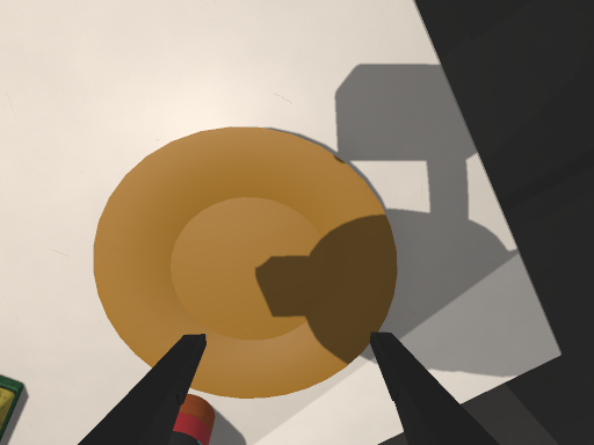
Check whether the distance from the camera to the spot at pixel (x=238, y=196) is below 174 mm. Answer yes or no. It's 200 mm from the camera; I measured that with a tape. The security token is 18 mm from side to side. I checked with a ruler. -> No.
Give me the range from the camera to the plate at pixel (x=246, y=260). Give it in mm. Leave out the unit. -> 215
